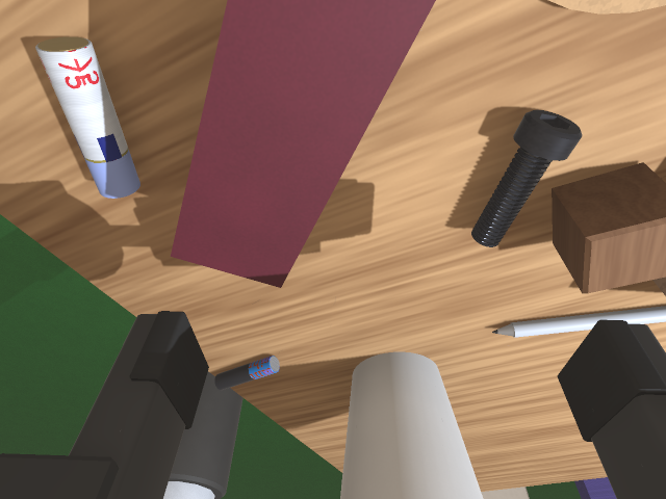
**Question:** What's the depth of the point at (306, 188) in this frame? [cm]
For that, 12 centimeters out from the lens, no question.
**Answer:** 12 centimeters

